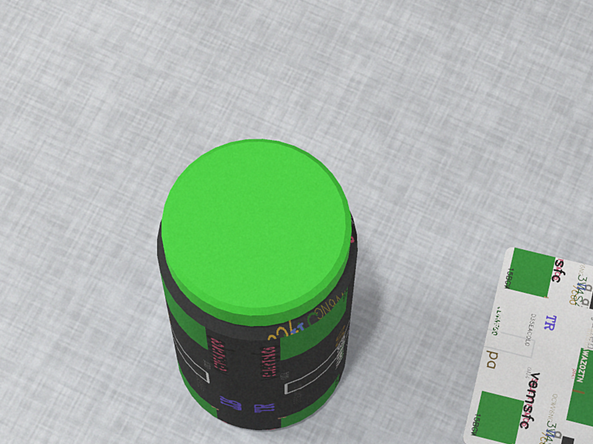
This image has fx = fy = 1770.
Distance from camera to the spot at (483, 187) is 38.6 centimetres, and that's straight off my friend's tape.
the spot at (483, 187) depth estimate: 38.6 centimetres.
